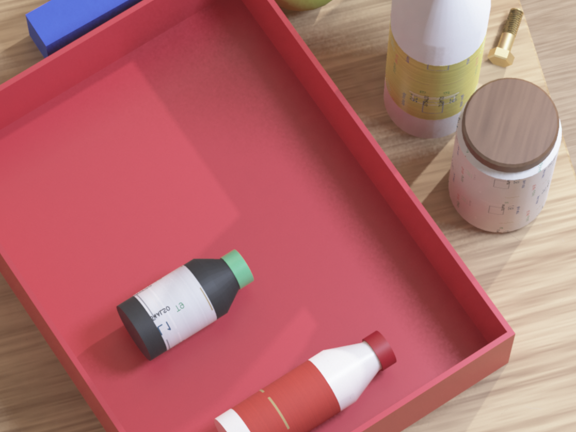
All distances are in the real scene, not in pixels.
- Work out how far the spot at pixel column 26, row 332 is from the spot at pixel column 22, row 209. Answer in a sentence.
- The direct distance between the spot at pixel column 26, row 332 and the spot at pixel column 22, row 209 works out to 0.1 meters.
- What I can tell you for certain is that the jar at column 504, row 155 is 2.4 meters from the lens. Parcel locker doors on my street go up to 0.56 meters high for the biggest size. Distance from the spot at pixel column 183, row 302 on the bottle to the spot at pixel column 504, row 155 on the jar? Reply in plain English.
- Straight-line distance, the spot at pixel column 504, row 155 on the jar to the spot at pixel column 183, row 302 on the bottle: 0.3 meters.
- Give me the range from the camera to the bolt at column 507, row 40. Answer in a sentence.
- The distance between the lens and the bolt at column 507, row 40 is 2.59 meters.
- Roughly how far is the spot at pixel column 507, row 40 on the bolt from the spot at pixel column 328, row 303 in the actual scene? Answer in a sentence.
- The spot at pixel column 507, row 40 on the bolt and the spot at pixel column 328, row 303 are 0.29 meters apart.
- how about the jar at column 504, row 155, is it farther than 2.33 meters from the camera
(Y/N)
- Y
